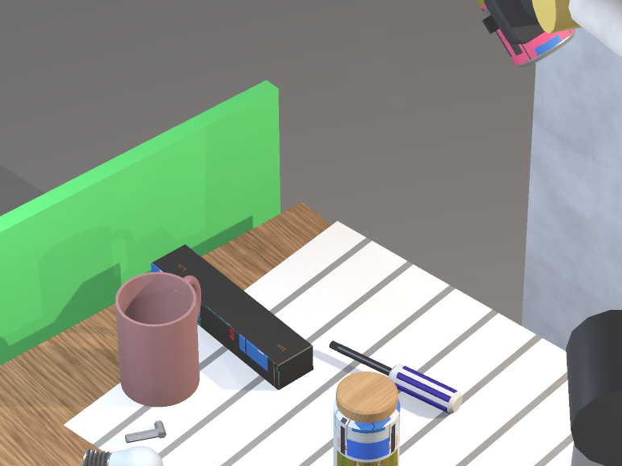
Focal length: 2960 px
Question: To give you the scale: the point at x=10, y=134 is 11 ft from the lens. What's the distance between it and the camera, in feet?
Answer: 11

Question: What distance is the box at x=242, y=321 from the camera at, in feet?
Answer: 7.4

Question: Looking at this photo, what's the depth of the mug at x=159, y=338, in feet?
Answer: 7.2

